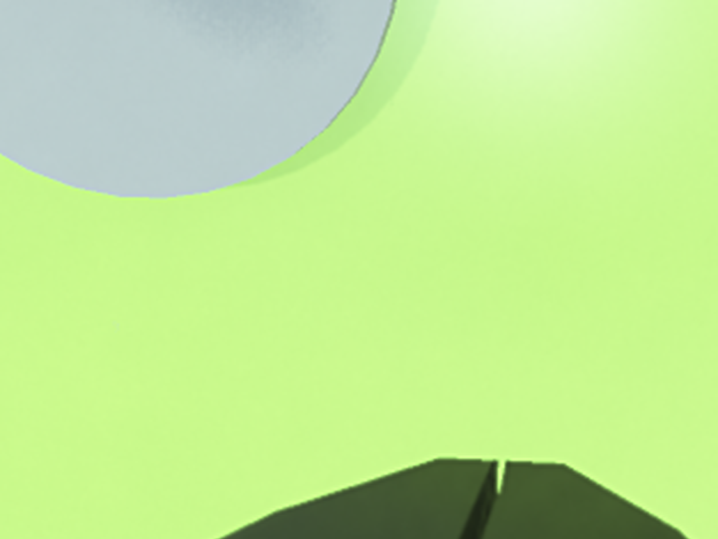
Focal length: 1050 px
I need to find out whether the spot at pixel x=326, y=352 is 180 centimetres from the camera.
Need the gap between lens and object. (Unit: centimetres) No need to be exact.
roughly 19 centimetres

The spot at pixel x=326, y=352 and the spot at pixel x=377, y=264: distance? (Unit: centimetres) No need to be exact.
roughly 2 centimetres

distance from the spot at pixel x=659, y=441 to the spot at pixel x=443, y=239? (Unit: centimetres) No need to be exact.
roughly 5 centimetres

